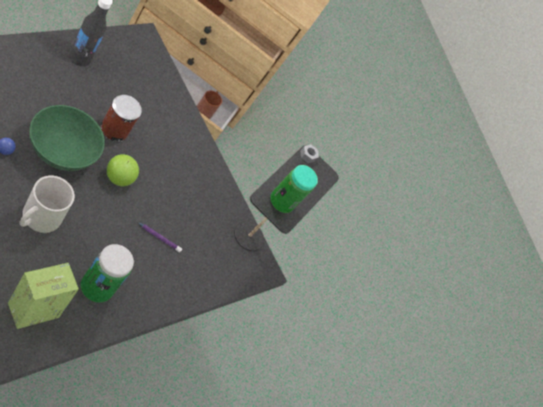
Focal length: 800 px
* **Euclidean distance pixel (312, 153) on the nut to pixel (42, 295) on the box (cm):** 75
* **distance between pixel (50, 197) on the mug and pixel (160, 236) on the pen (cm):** 28
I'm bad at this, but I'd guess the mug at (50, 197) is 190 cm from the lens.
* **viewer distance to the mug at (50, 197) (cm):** 188
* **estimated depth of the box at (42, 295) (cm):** 160
